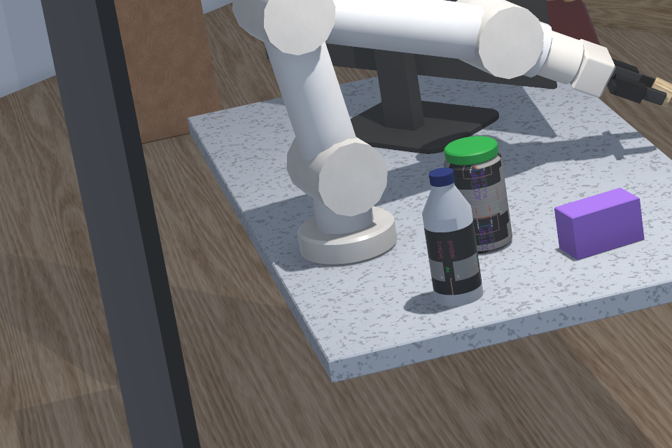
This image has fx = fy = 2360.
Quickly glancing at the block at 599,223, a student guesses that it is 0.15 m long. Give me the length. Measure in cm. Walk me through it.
Distance from the camera ≈ 296.5 cm
Opposite edges: (558, 236), (640, 211)
Size in the image = √((640 − 558)² + (236 − 211)²) = 86 px
Physical size = distance from the camera × size in the image / focal length = 296.5 × 86 / 2360 = 10.8 cm
